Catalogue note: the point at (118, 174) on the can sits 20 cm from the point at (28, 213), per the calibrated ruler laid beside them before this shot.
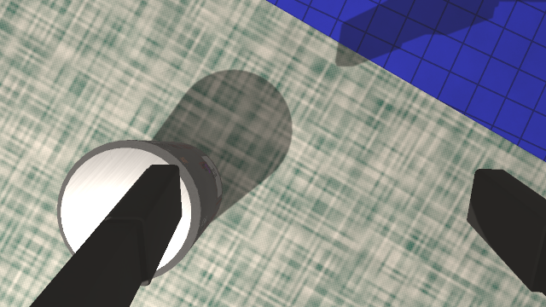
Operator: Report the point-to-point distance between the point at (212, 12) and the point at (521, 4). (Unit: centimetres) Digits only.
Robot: 30
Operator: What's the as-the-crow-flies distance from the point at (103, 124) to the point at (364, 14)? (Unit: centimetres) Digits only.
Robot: 27.4
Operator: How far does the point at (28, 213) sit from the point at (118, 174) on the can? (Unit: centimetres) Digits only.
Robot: 20
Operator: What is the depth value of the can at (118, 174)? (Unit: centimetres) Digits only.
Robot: 26.8
